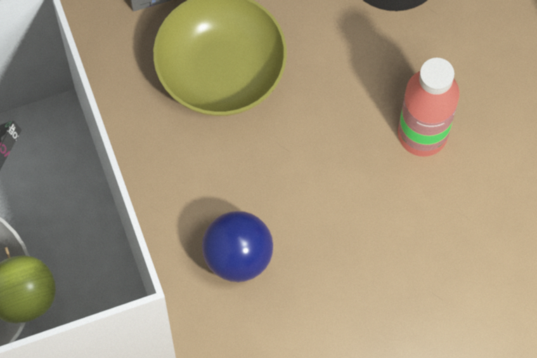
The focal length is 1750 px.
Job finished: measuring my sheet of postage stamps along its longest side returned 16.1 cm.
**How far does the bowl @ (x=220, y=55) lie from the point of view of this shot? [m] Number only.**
1.73

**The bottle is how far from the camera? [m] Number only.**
1.59

